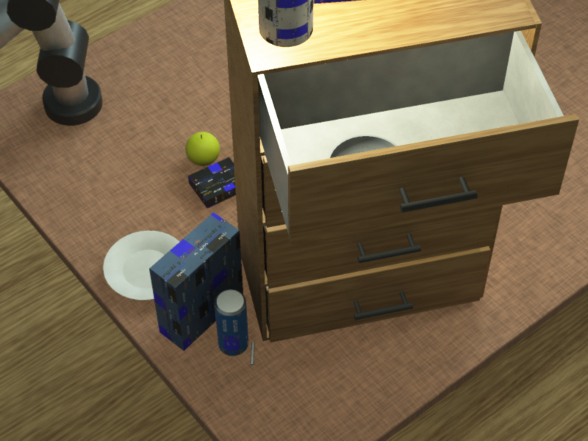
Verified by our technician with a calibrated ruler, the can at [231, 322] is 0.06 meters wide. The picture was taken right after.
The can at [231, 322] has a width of 0.06 meters.
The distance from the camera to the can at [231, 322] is 2.35 meters.
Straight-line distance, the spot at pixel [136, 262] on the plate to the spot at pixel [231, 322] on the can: 0.34 meters.
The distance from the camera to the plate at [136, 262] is 2.59 meters.
